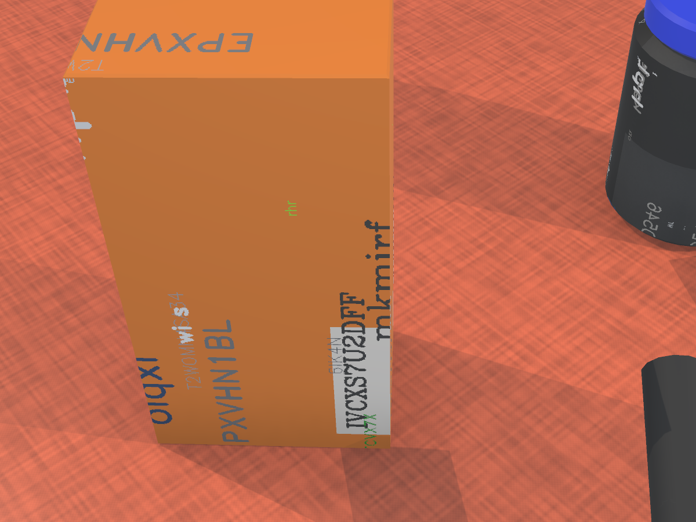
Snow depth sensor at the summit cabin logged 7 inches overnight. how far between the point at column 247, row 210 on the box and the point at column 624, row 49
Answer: 14.2 inches
